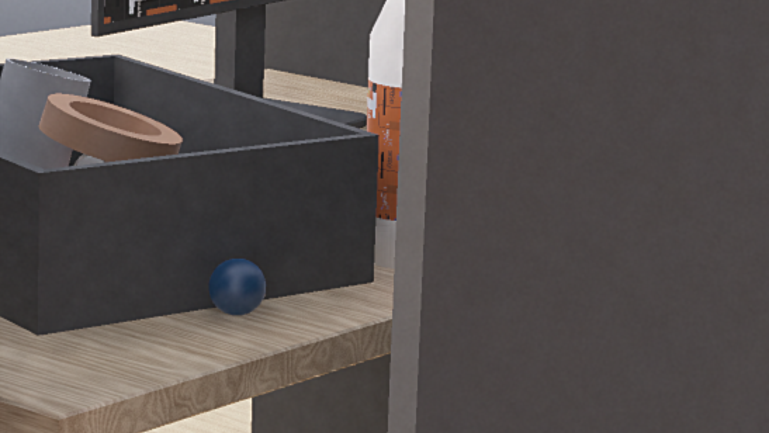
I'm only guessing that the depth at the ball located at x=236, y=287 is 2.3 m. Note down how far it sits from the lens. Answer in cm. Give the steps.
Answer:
Actual size ≈ 4.1 cm
Endpoints: (217, 267), (256, 306)
Size in pixels = √((256 - 217)² + (306 - 267)²) = 55 px
Focal length ≈ 2400 px
Distance from the camera = focal length × actual size / size in pixels = 2400 × 4.1 / 55 = 178.9 cm
